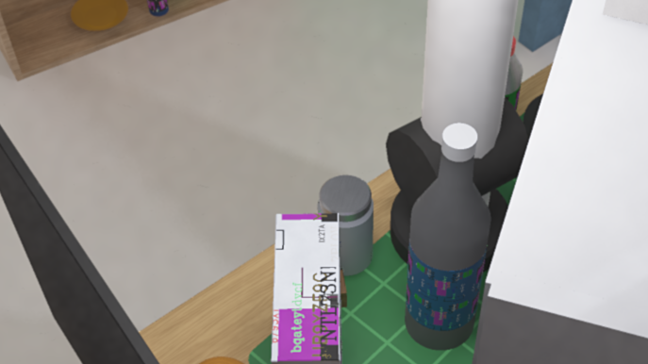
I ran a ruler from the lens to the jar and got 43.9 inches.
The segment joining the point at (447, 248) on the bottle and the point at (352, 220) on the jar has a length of 6 inches.
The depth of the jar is 43.9 inches.
